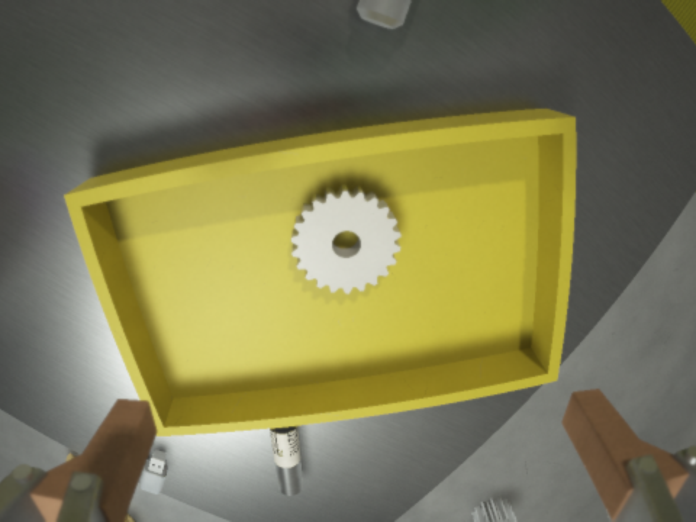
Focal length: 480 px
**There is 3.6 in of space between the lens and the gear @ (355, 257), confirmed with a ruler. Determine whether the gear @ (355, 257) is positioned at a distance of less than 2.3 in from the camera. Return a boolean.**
False

